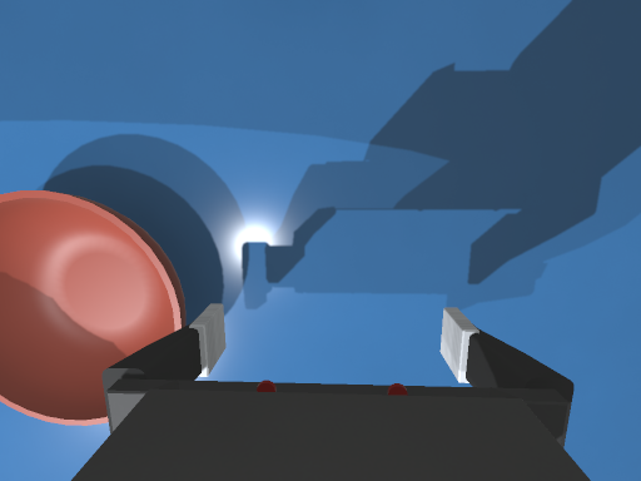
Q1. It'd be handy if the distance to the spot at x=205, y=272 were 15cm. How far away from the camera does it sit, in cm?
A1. 16.9cm

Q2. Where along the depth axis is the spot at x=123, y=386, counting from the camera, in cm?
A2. 8.7cm

